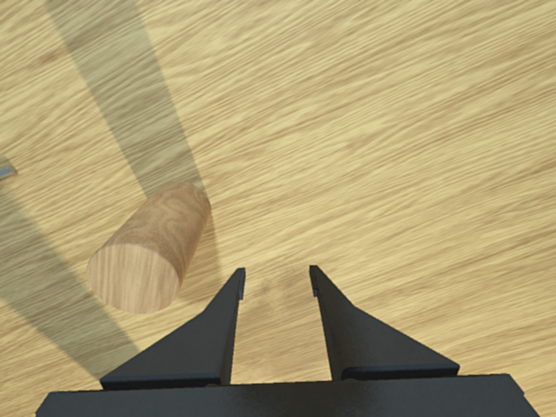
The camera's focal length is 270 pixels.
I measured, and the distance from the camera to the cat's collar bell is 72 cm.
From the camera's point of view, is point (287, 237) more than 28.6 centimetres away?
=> no
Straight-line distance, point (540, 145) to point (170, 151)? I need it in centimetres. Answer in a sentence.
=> The 3D distance between point (540, 145) and point (170, 151) comes to 28.2 centimetres.
